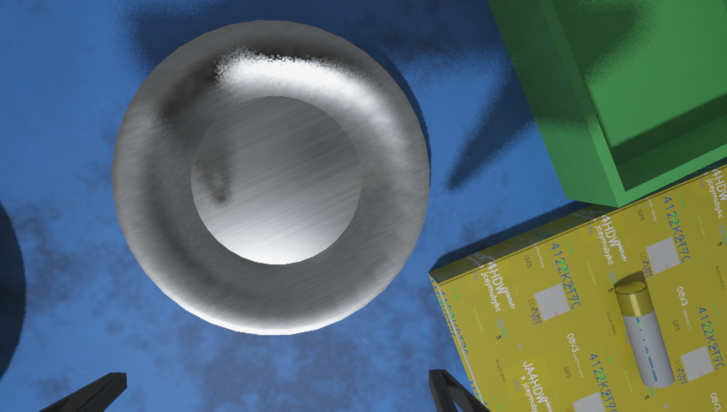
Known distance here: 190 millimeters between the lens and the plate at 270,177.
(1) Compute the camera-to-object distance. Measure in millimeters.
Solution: 190 millimeters
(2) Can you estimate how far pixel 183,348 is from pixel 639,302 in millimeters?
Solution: approx. 177 millimeters
